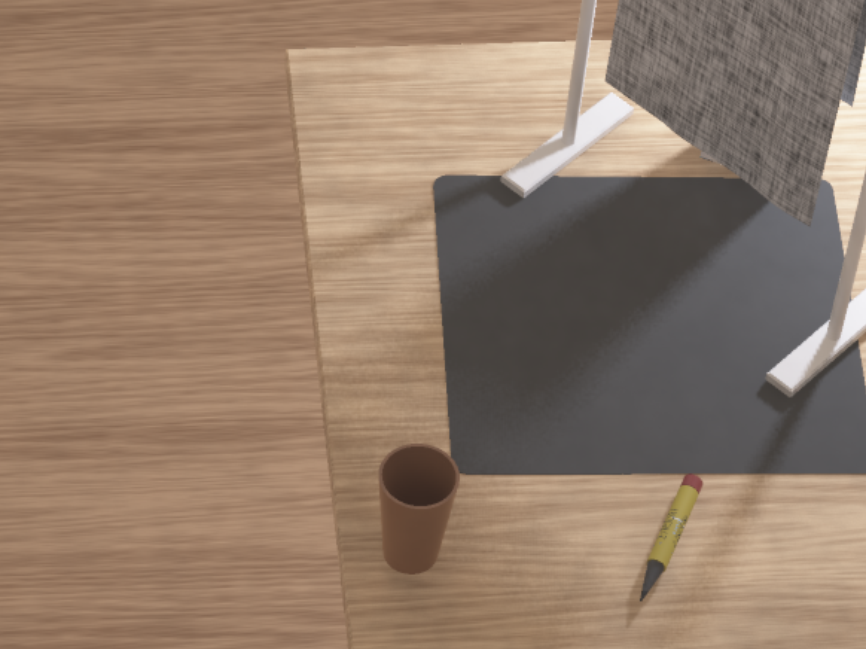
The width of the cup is 0.06 metres.
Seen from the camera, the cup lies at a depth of 3.12 metres.
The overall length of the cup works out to 0.12 metres.
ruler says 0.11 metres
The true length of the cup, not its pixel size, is 0.11 metres.
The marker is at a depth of 2.99 metres.
